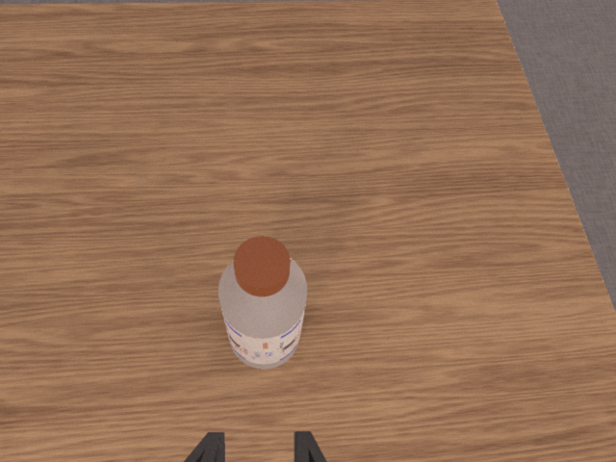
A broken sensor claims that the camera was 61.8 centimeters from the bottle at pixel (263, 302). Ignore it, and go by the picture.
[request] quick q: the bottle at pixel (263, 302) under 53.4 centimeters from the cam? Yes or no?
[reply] yes
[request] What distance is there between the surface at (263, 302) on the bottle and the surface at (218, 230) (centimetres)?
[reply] 15.6
